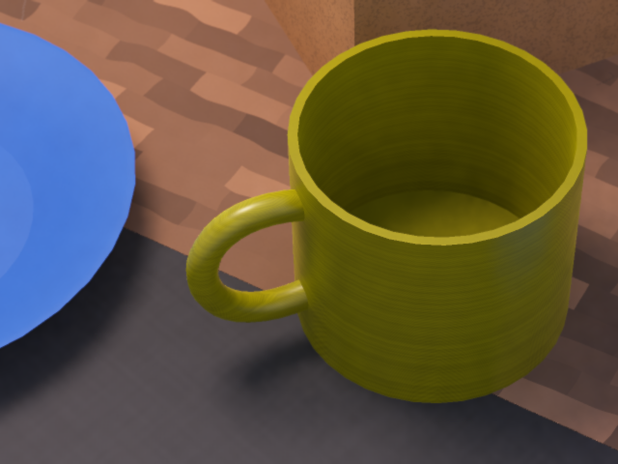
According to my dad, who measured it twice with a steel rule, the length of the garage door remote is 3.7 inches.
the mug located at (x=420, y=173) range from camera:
26 inches
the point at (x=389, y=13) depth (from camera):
25.5 inches
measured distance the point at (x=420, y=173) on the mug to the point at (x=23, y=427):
6.3 inches
